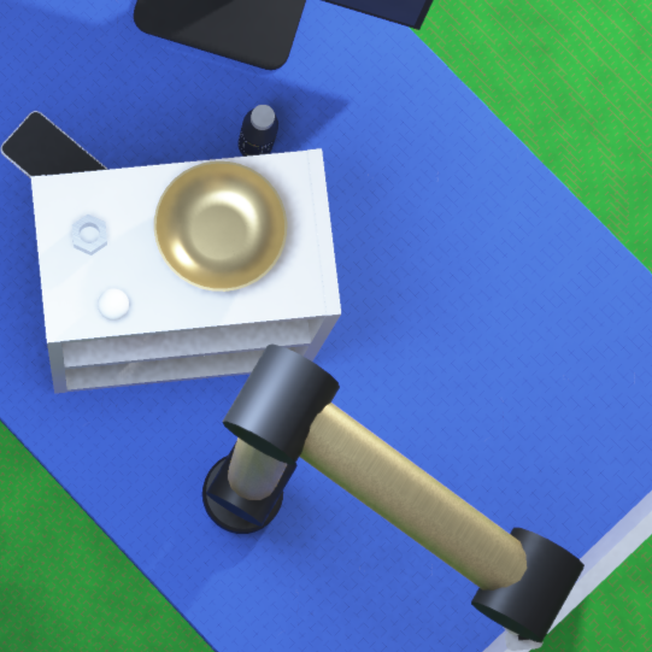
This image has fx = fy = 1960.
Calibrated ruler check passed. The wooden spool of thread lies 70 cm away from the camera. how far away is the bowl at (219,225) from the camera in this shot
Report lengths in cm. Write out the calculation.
Actual size ≈ 15.1 cm
Opposite edges: (153, 226), (286, 226)
Size in pixels = 286 − 153 = 133 px
Distance from the camera = focal length × actual size / size in pixels = 1960 × 15.1 / 133 = 222.5 cm
